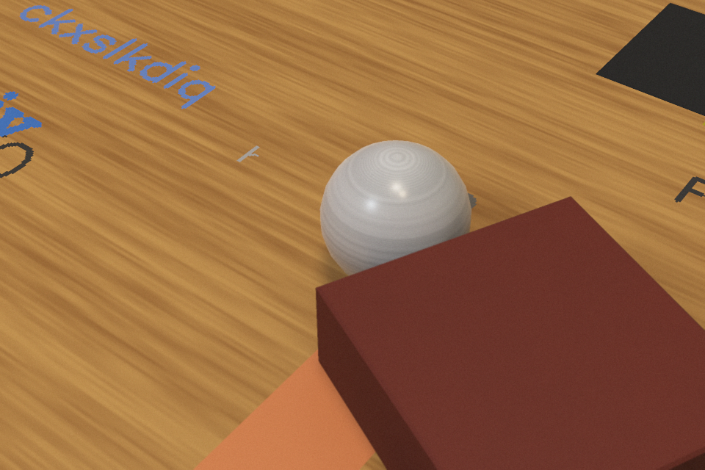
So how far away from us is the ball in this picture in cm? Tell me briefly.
Measured from the camera, the ball is 26.7 centimetres away.

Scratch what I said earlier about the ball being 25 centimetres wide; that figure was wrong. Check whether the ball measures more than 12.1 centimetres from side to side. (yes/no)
no

